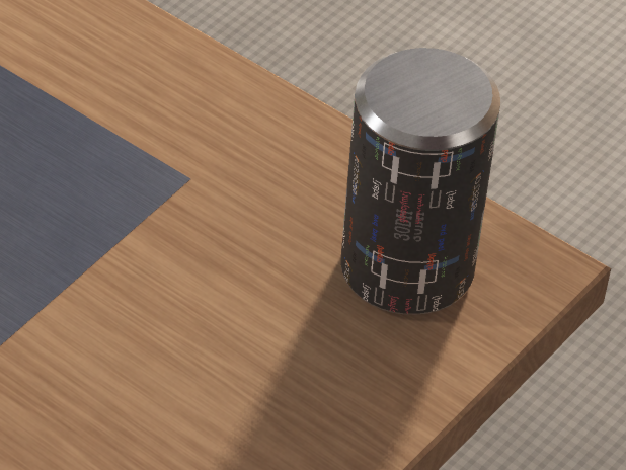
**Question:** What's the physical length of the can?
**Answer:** 0.132m

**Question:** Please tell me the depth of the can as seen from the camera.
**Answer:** 1.024m

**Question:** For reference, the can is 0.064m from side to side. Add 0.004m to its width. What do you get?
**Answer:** 0.068m

